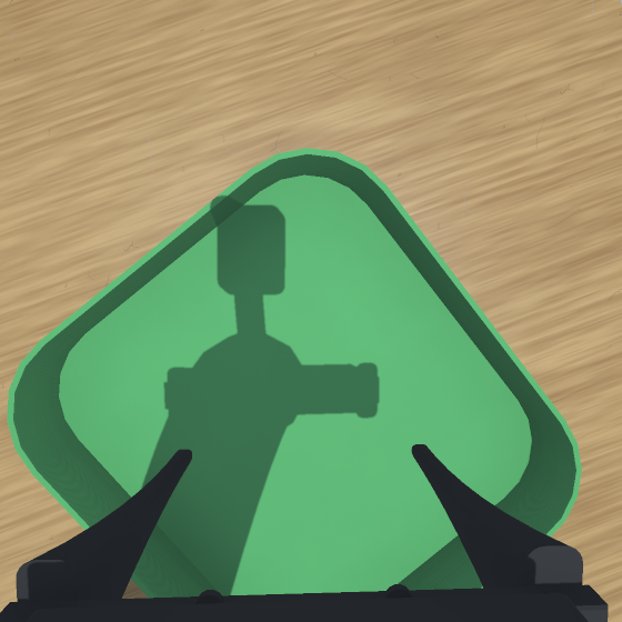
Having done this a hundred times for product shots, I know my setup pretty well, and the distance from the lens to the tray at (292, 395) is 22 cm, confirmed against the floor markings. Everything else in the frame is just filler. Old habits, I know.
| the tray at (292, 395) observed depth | 22 cm |
